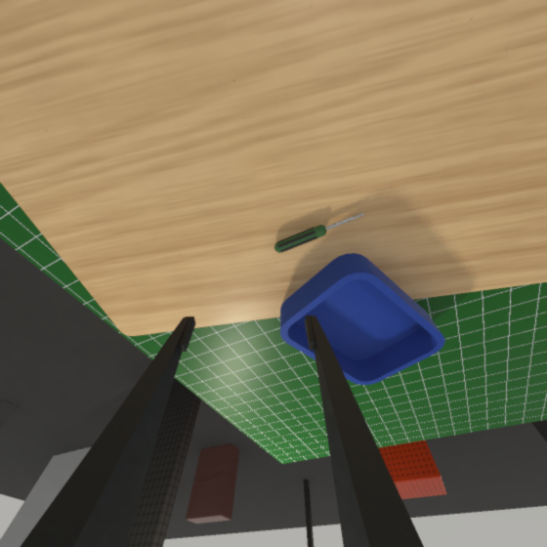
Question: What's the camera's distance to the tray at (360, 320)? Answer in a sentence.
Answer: The depth is 29.9 cm.

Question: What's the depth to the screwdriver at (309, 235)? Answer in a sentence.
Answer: It's roughly 22.7 cm from the lens.

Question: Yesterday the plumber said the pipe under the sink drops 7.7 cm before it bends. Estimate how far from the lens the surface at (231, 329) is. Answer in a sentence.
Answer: I'd say 31.7 cm.

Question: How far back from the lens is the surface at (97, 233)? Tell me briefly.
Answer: Depth: 24.2 cm.

